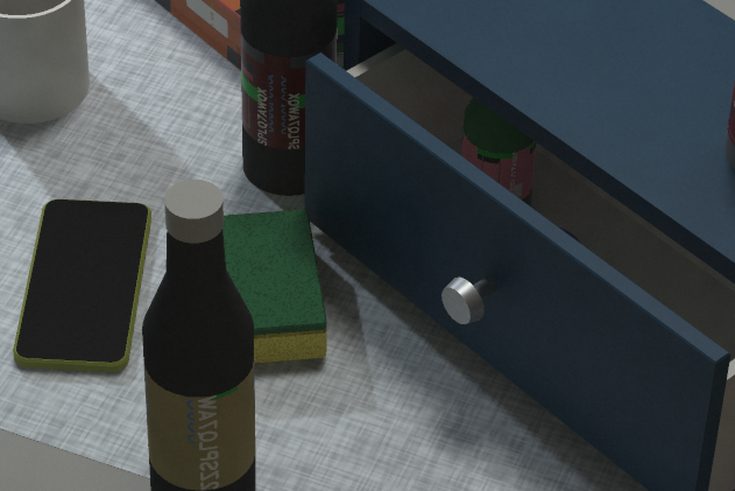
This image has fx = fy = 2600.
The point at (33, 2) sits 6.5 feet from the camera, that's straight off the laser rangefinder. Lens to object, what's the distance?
6.5 feet
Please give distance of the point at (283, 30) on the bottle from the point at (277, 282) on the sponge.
0.6 feet
